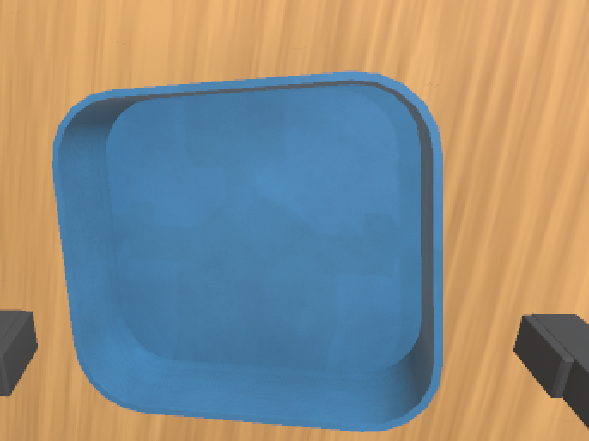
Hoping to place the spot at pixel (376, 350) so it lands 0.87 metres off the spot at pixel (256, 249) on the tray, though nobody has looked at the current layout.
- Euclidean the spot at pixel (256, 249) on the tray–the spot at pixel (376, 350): 0.08 metres
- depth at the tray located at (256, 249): 0.26 metres
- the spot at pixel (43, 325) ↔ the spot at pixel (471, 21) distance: 0.29 metres
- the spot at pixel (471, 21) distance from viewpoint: 0.22 metres
